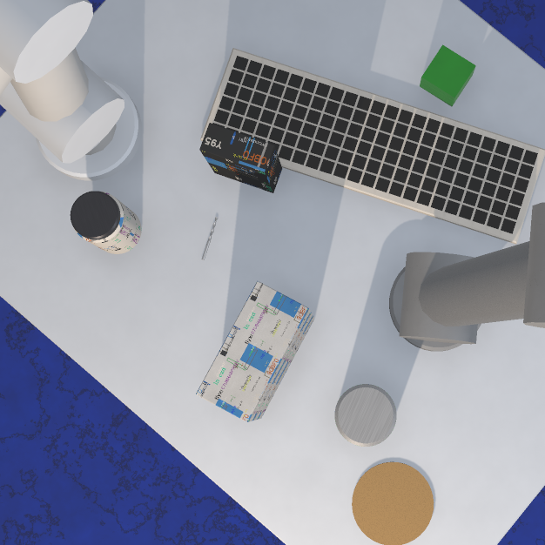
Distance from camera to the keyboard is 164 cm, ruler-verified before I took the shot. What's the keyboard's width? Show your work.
Distance from the camera = 164.0 cm (your figure)
Edge pixels: (358, 191), (388, 98)
Apparent span = √((388 − 358)² + (191 − 98)²) = 98 px
Focal length ≈ 1250 px
Actual span = distance from the camera × apparent span / focal length = 164.0 × 98 / 1250 = 12.9 cm
